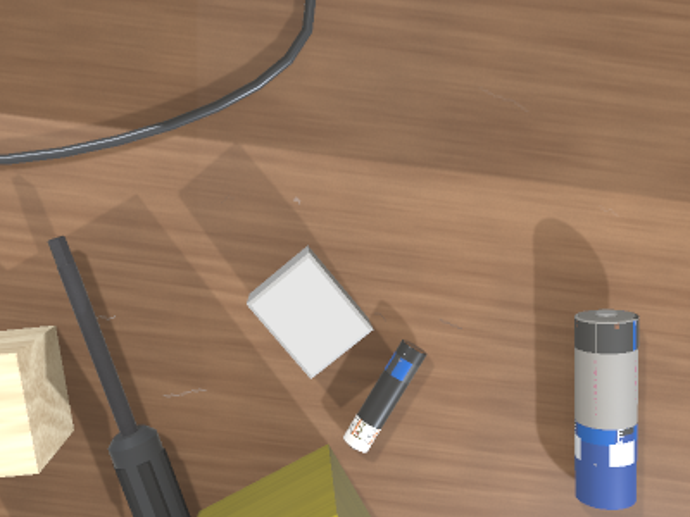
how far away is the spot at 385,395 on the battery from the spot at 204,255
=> 3.3 in
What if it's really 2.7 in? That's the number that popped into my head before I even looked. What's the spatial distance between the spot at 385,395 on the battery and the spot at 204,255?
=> 3.3 in
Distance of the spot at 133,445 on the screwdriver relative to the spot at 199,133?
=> 4.5 in
